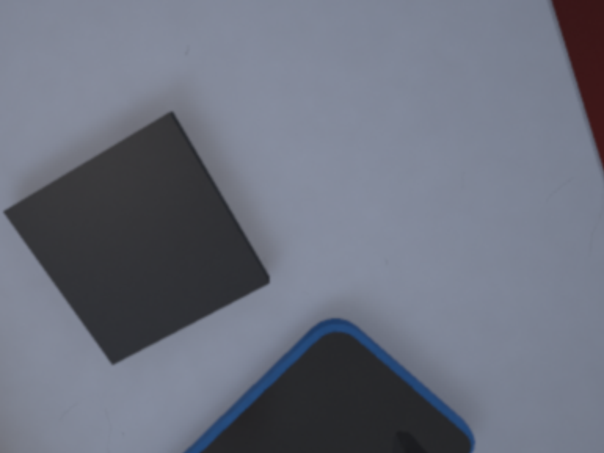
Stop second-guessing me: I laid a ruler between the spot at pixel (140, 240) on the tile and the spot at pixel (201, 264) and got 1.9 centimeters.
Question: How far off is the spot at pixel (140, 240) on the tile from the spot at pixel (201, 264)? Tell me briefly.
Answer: It comes to 1.9 centimeters.

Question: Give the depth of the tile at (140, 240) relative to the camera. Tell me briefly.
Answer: 16.3 centimeters.

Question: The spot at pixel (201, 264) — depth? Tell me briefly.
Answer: The camera is 16.6 centimeters from the spot at pixel (201, 264).

